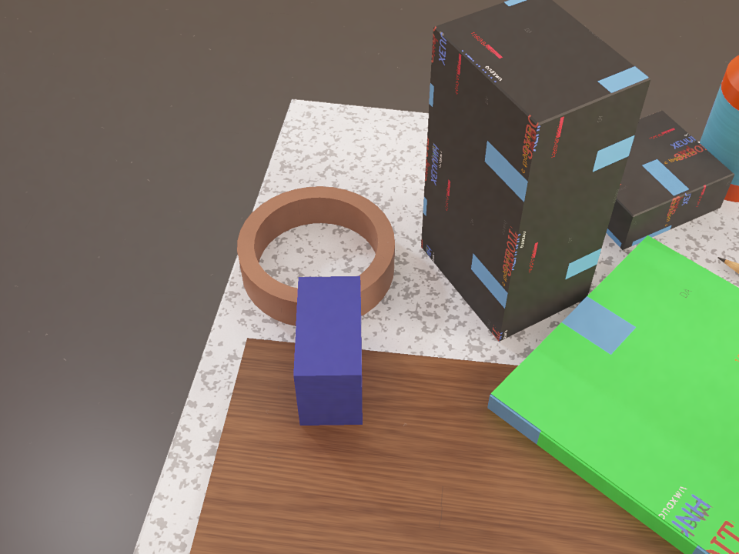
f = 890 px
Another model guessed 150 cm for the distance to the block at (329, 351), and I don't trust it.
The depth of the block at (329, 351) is 46.1 cm.
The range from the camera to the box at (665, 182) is 56.6 cm.
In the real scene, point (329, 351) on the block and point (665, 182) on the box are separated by 25.3 cm, point to point.
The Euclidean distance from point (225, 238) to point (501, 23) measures 111.5 cm.
